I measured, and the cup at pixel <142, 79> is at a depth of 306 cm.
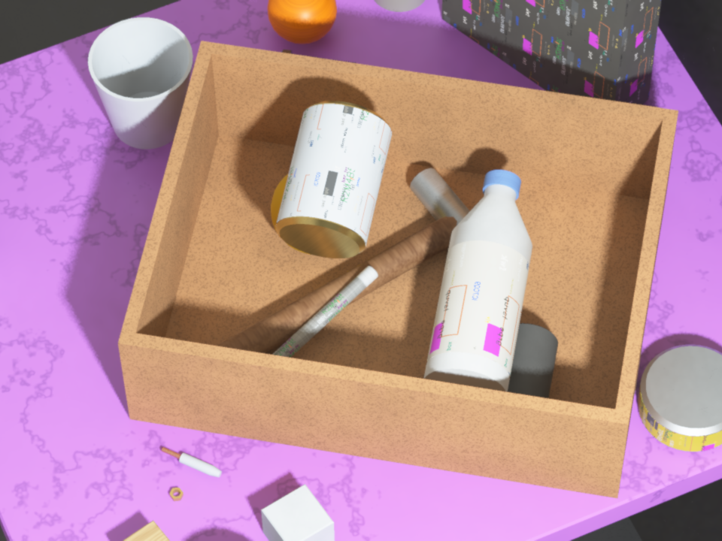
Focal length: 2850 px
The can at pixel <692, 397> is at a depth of 282 cm.
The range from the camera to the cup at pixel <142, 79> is 306 cm.
